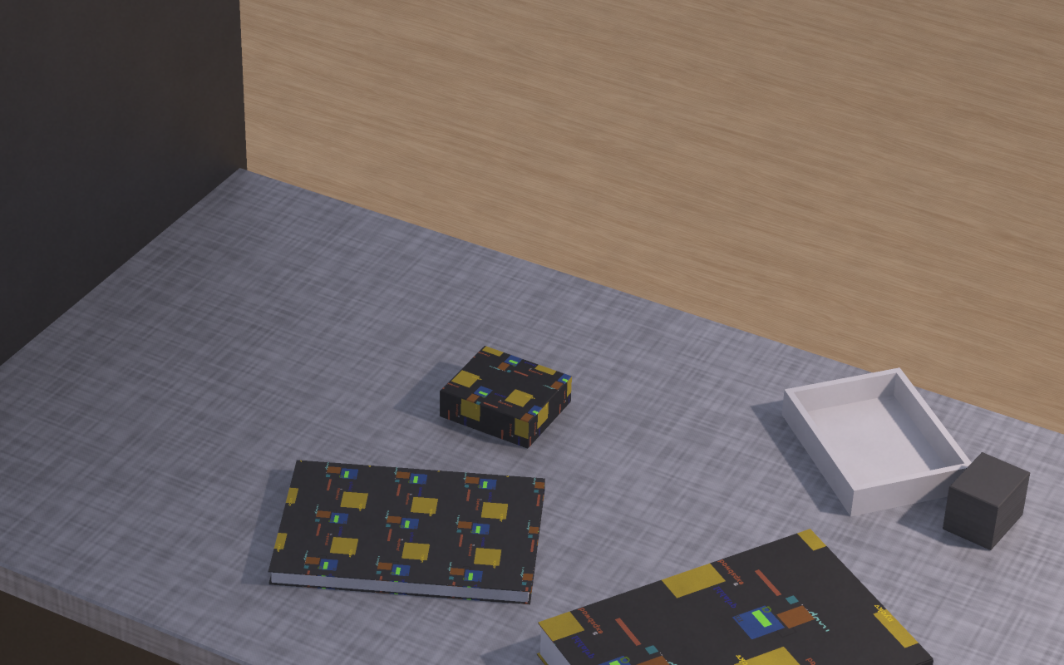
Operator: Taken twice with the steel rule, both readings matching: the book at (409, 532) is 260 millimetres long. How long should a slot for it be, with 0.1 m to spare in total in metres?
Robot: 0.36 m
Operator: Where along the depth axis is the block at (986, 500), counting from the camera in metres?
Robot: 2.58 m
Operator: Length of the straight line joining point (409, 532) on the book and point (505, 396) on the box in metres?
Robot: 0.23 m
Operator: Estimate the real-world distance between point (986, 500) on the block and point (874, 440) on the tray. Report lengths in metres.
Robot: 0.19 m
